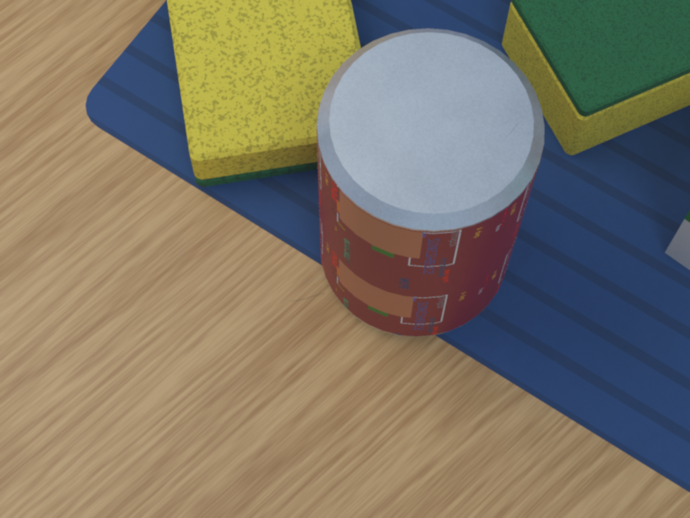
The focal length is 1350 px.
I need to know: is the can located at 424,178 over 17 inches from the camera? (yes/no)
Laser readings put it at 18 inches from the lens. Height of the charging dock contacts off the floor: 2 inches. Yes
